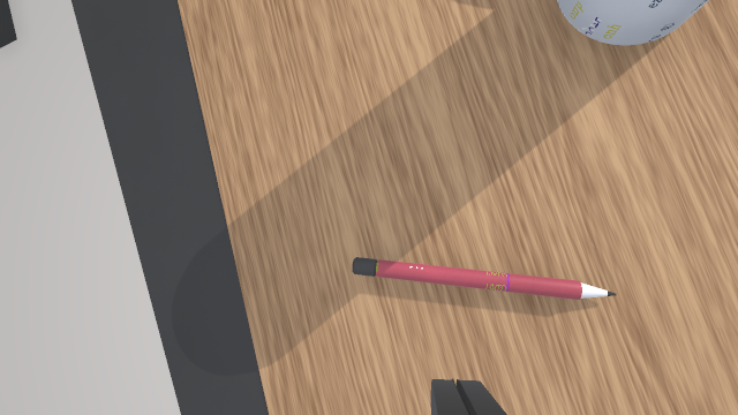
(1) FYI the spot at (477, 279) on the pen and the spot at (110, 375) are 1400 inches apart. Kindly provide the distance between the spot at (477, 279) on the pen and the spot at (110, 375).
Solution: About 57.1 inches, going by the photo. Is 1400 inches a typo?
